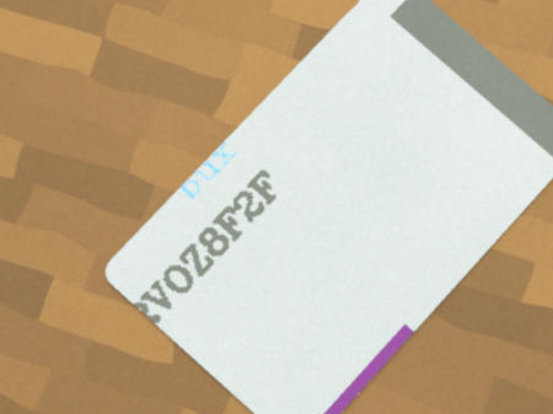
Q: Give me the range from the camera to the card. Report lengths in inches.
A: roughly 12.4 inches
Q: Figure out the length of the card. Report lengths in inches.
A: roughly 3.4 inches
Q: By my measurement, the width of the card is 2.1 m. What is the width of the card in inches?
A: 2.1 m can't be right. It looks like about 2.1 inches.
